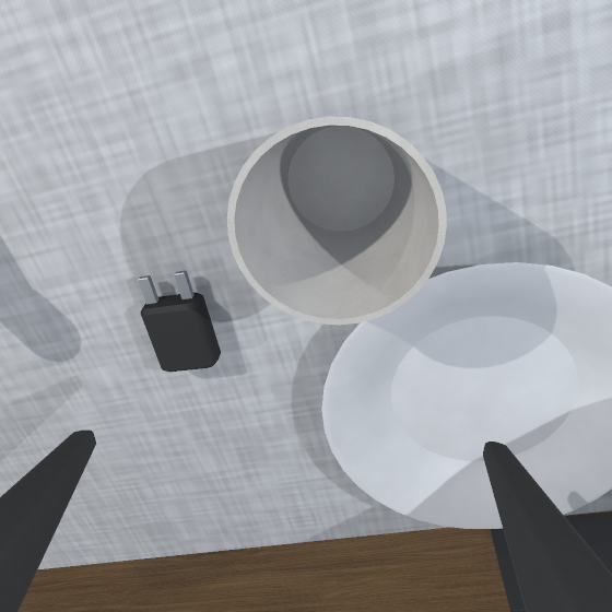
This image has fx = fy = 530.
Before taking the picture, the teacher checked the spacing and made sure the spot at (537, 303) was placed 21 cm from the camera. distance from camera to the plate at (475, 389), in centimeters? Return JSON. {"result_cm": 23.8}
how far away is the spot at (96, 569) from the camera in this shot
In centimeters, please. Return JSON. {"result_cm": 141.6}
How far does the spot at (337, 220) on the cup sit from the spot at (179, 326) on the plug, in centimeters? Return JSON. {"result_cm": 7.9}
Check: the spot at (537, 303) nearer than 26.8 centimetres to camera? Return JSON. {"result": true}
